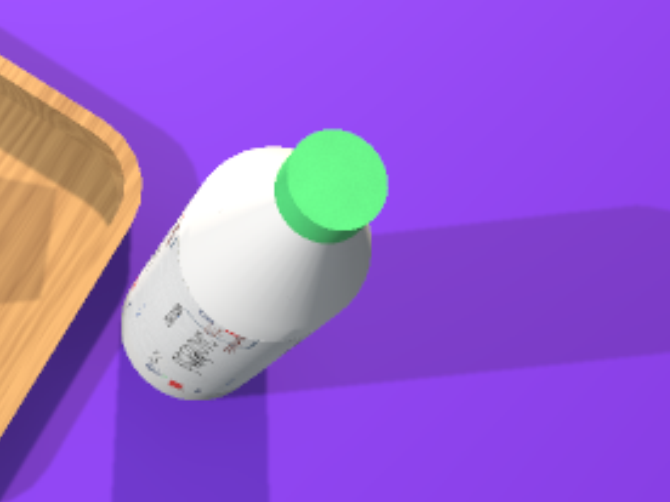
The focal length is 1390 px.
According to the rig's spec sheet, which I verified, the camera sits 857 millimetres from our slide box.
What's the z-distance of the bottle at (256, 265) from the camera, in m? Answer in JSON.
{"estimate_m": 0.42}
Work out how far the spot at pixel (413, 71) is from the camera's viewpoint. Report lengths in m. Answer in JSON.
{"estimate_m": 0.628}
